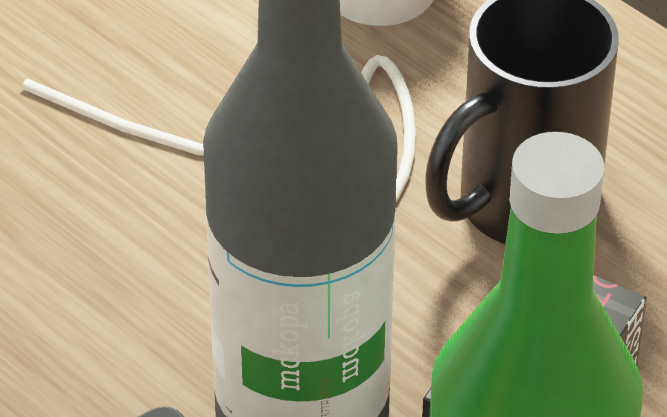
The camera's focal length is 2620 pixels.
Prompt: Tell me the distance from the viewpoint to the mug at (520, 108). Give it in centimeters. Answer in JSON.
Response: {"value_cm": 117.1}

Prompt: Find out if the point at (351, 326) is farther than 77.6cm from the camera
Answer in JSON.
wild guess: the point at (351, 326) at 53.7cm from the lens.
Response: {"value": true}

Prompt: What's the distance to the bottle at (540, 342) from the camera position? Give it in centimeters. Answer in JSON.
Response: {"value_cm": 89.5}

